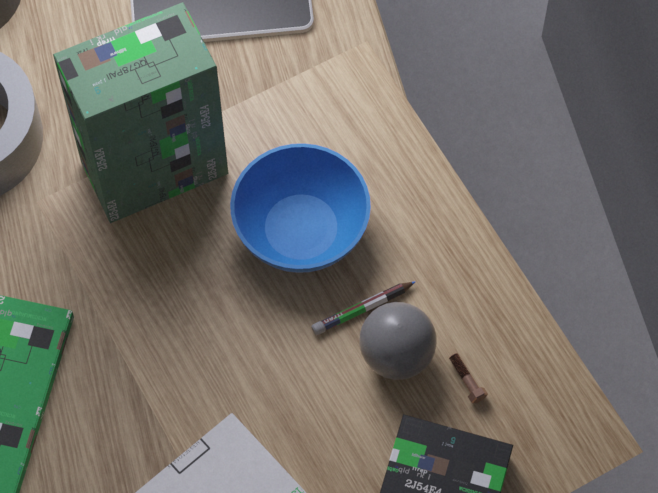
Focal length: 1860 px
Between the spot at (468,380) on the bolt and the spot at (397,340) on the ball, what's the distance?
0.07 meters.
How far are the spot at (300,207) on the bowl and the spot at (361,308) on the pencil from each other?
0.1 meters.
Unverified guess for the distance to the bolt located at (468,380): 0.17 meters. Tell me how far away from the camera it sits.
1.37 meters.
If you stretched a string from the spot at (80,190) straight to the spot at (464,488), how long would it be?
0.38 meters.
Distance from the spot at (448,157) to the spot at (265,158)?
0.97 meters.
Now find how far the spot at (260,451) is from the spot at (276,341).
0.09 meters.
